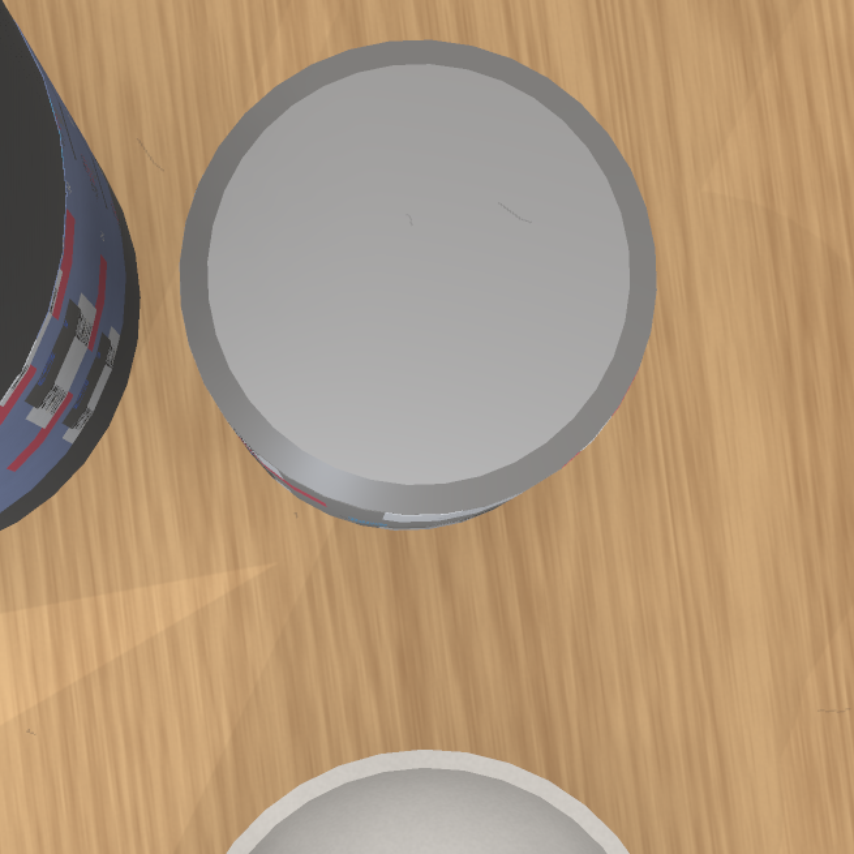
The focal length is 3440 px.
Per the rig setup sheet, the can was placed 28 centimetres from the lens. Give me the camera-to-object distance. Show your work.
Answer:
Depth = 28.0 cm (as stated)
There's nothing to calculate: the depth is 28.0 cm.
